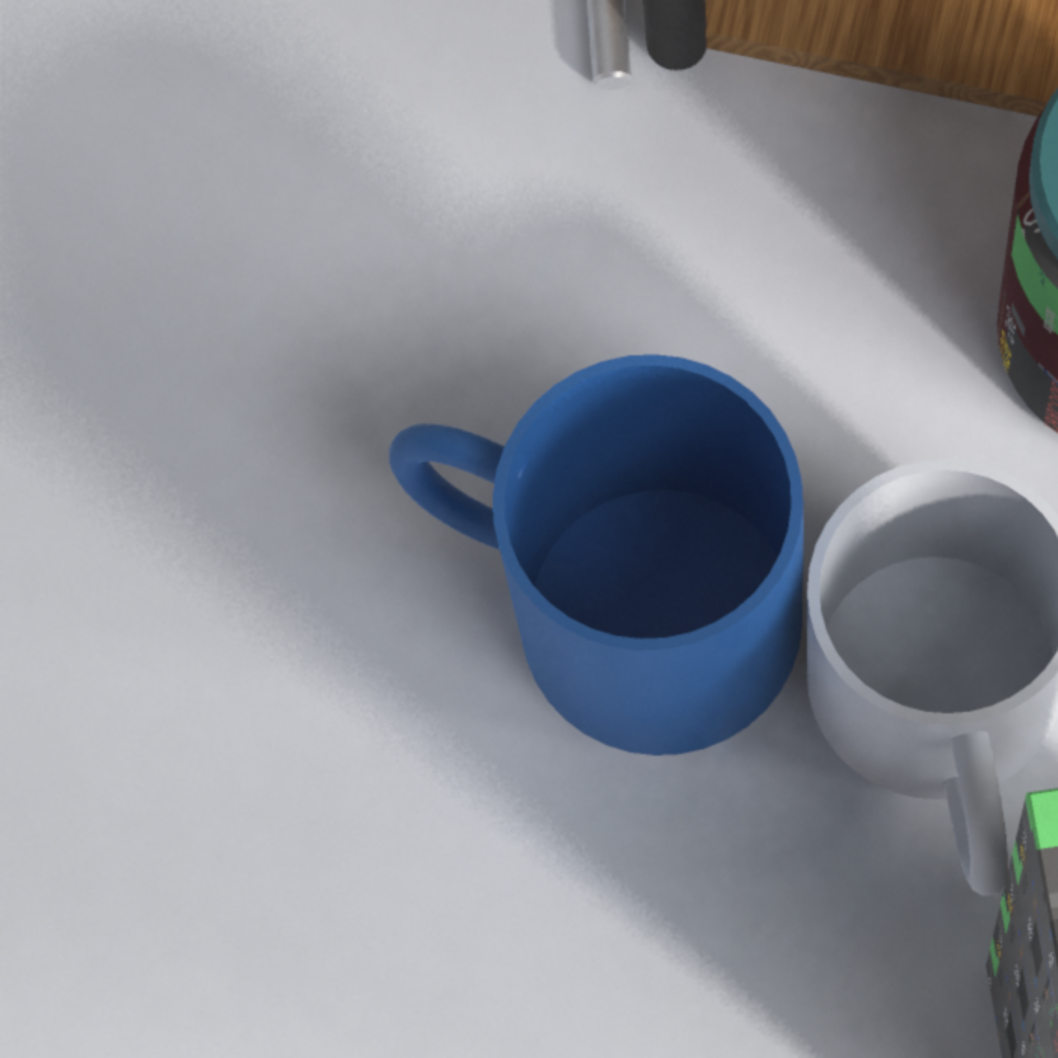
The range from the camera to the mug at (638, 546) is 1110 mm.
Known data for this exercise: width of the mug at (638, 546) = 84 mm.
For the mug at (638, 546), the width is 84 mm.
